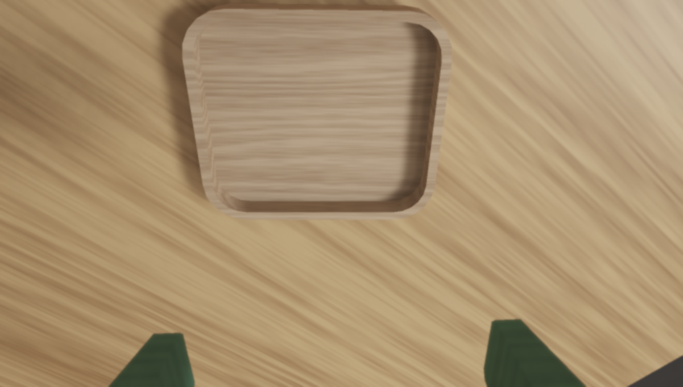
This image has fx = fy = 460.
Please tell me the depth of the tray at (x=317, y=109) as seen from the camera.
7.9 inches.
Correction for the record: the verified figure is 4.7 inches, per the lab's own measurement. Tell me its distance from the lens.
4.7 inches.
